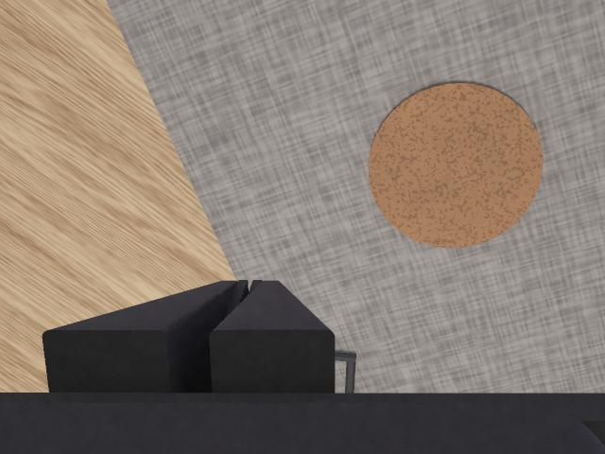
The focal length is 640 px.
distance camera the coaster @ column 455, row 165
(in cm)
approx. 38.1 cm
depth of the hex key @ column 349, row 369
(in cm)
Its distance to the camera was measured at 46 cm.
46 cm
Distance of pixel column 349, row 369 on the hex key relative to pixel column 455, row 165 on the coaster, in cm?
approx. 16.6 cm
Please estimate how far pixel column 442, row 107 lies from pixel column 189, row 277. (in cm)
approx. 20.9 cm
